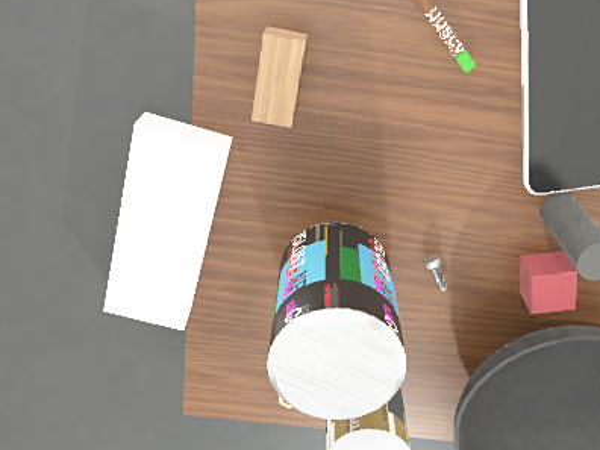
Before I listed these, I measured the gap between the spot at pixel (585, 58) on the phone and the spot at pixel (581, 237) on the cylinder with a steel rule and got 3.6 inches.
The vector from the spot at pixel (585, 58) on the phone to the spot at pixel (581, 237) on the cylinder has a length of 3.6 inches.
